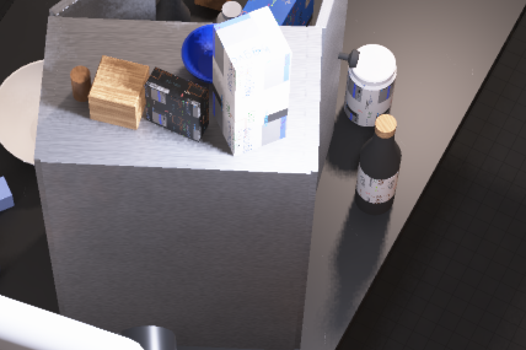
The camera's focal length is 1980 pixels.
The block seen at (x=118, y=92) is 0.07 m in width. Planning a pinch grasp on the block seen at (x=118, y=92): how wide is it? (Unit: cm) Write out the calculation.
Actual span = 7.0 cm, as given
Answer: 7.0 cm
